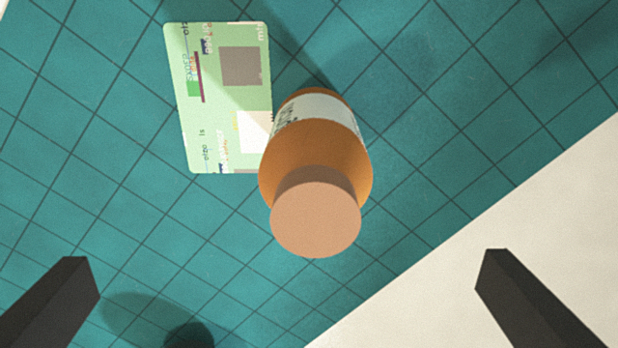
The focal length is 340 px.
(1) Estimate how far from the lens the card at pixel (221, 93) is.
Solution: The camera is 18.8cm from the card at pixel (221, 93).
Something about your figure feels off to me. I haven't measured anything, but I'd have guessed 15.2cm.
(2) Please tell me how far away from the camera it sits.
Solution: The camera is 18.8cm from the card at pixel (221, 93).
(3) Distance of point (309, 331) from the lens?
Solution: Its depth is about 27.5cm.
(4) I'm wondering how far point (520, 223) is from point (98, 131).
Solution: It's about 27.8cm.
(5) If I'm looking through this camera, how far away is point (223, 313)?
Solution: That's 26.7cm.
